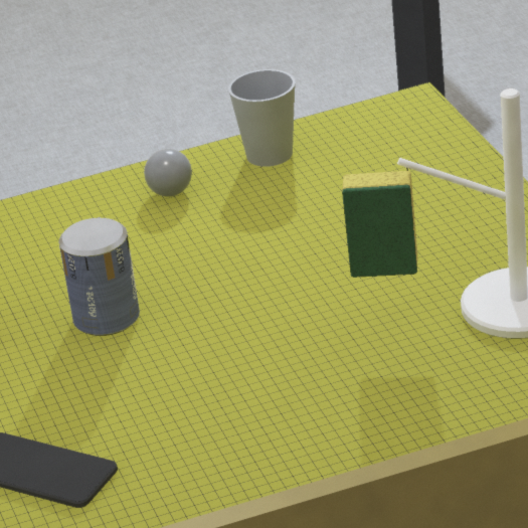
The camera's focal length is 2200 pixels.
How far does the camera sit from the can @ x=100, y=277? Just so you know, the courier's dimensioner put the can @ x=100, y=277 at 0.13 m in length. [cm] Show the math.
True size ≈ 13.0 cm (your figure)
Edge pixels: (90, 219), (109, 334)
Size in pixels = √((109 - 90)² + (334 - 219)²) = 117 px
Distance = focal length · true size / size in pixels = 2200 · 13.0 / 117 = 244.4 cm
